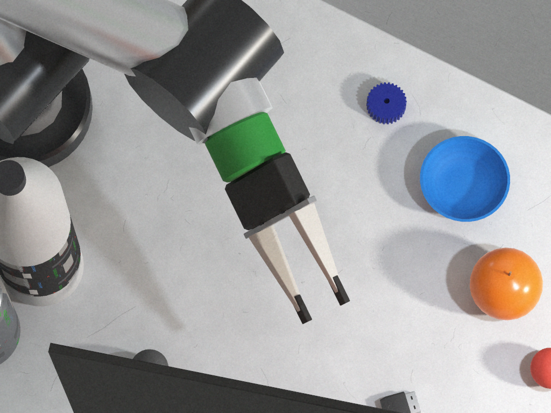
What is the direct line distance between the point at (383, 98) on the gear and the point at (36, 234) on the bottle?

0.46 meters

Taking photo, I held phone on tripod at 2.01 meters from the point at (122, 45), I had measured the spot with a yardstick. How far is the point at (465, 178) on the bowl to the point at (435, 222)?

0.05 meters

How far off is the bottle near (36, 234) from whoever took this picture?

1.98 meters

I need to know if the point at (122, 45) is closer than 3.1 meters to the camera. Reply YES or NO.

YES

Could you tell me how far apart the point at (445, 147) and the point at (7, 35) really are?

0.44 meters

